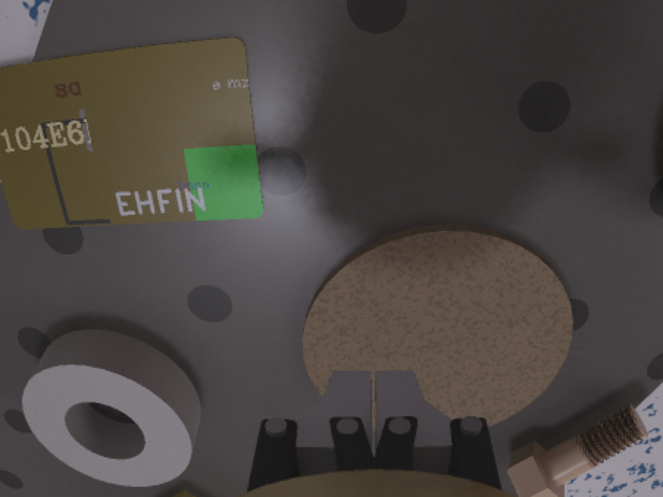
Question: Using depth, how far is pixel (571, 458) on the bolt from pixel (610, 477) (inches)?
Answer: 2.3

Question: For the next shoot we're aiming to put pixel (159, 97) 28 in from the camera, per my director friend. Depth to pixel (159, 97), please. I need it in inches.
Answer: 6.3

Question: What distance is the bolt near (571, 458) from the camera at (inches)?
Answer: 8.3

